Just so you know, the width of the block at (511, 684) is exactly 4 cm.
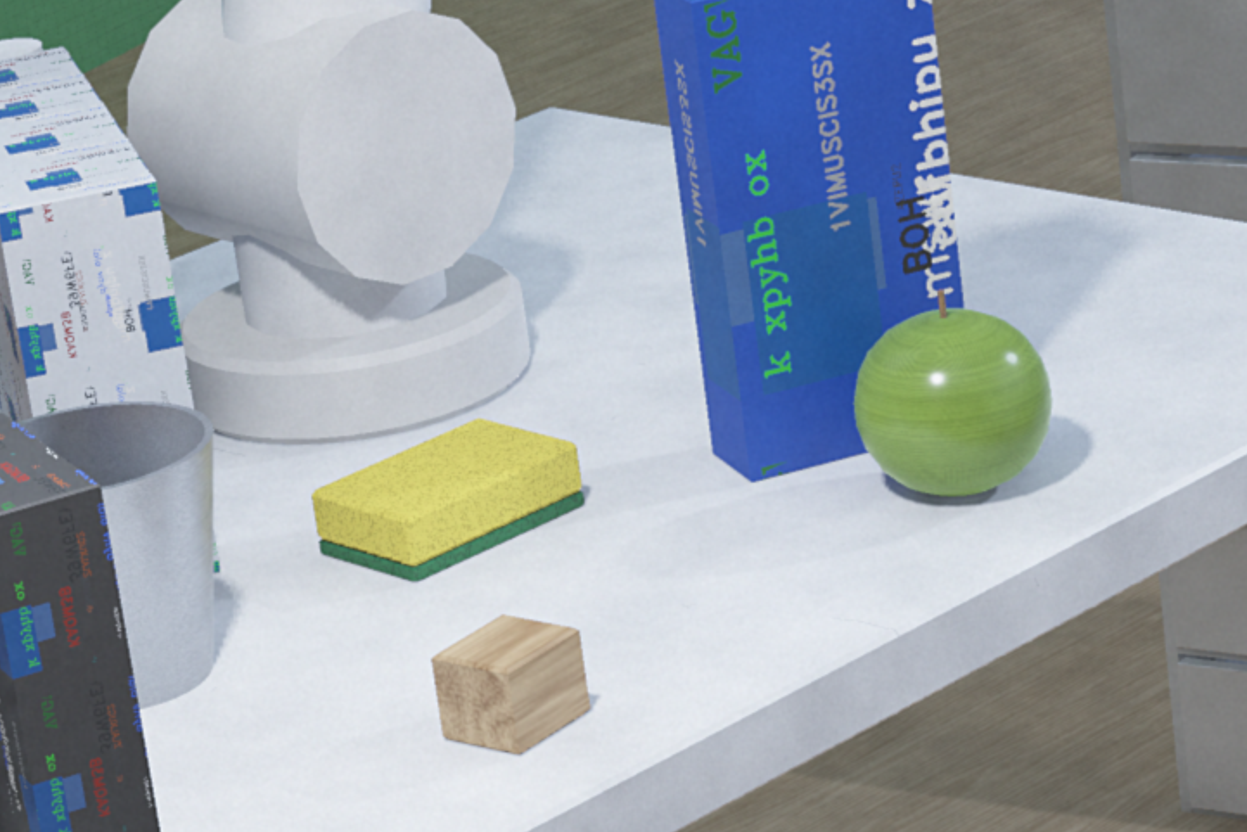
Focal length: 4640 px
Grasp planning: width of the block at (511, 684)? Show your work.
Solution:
Physical span: about 4.0 cm (from the question)
There's nothing to calculate: the width is 4.0 cm.
